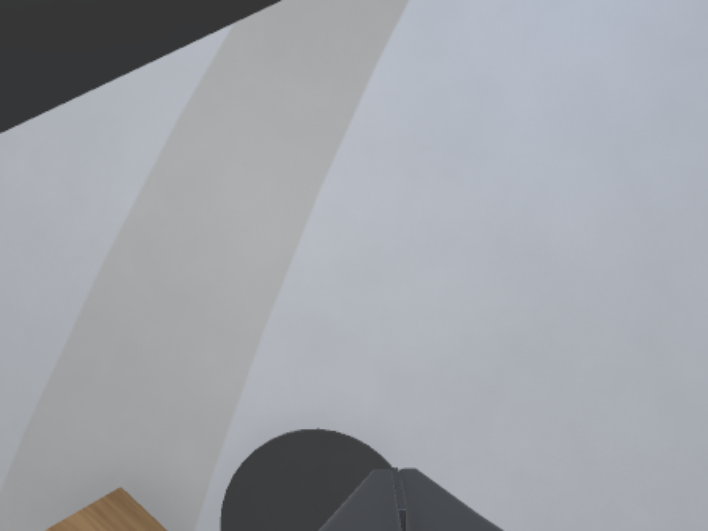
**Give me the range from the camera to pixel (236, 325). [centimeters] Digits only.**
23.9

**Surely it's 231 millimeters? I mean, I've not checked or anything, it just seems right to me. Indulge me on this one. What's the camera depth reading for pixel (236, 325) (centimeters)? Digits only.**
23.9

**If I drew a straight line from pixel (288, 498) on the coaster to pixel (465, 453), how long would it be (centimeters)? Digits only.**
9.2

